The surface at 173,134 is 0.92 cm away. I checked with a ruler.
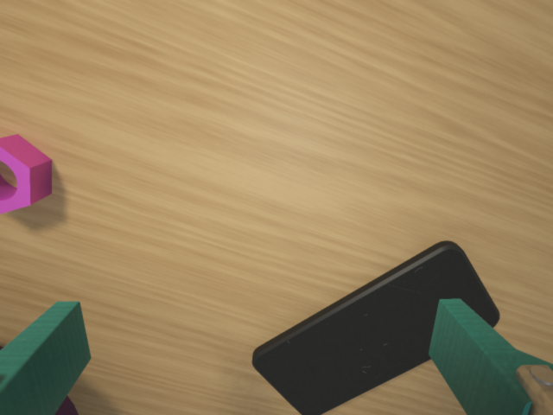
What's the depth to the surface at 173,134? I think there's been a mix-up: it looks like 16.4 cm, not 0.92 cm.
